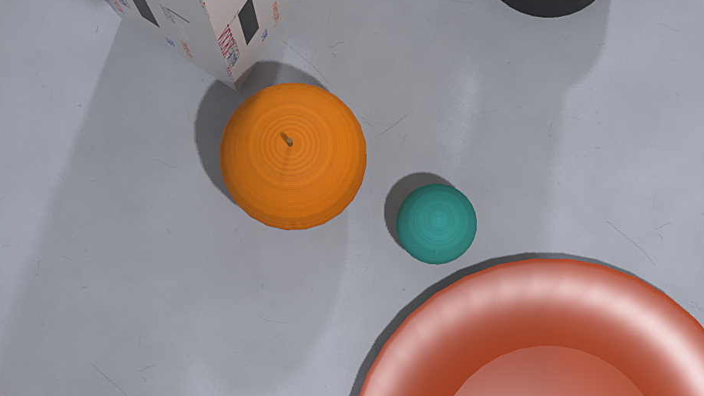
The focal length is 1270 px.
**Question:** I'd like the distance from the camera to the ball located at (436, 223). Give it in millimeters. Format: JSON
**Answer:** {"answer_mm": 649}

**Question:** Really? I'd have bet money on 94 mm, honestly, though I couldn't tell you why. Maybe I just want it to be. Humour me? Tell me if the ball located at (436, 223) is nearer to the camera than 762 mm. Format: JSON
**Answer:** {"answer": true}

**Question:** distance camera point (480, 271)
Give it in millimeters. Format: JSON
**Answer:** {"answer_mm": 674}

